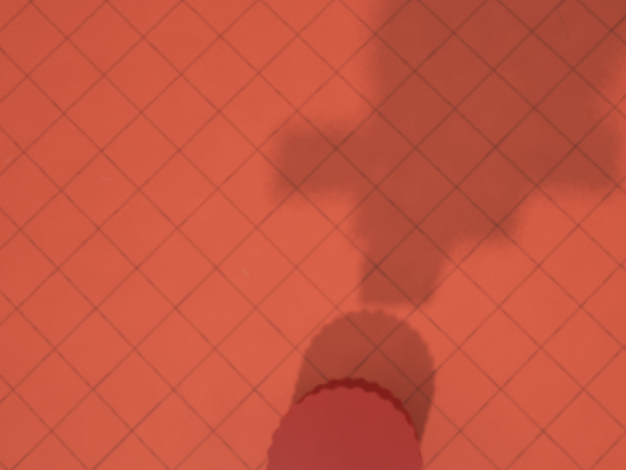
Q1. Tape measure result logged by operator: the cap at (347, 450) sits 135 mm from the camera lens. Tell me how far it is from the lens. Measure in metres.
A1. 0.135

